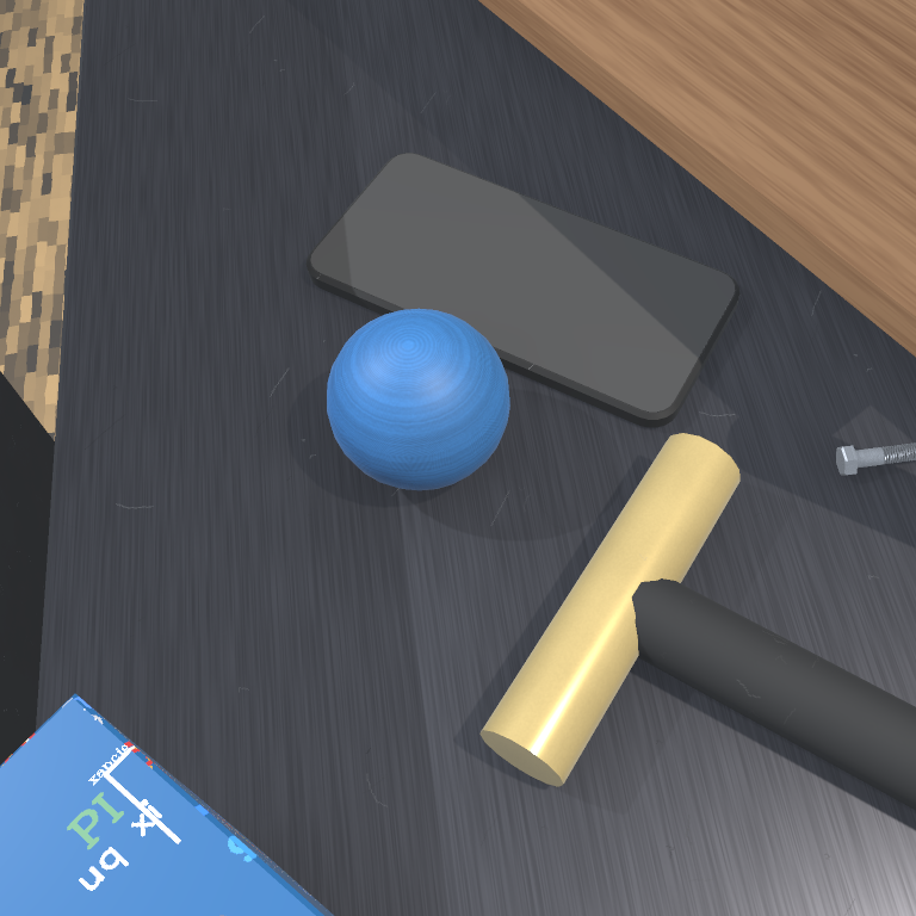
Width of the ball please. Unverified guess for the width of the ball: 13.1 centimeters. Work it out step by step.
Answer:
Distance from the camera ≈ 32.3 cm
Edge pixels: (327, 399), (508, 399)
Size in the image = 508 - 327 = 181 px
Focal length ≈ 1070 px
Physical size = distance from the camera · size in the image / focal length = 32.3 · 181 / 1070 = 5.5 cm
